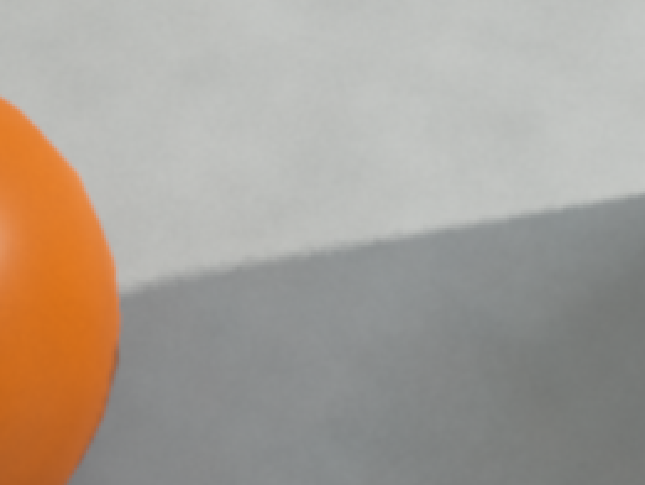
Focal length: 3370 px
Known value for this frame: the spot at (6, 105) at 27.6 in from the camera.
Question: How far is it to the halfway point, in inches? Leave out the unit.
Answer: 13.8

